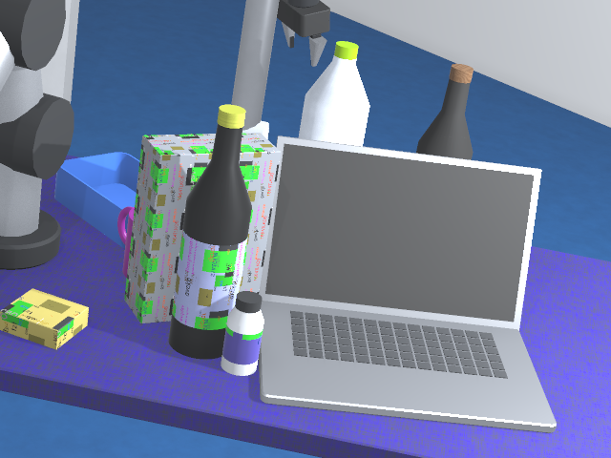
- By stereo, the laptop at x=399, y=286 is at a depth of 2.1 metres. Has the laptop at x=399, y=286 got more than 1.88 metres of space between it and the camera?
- yes
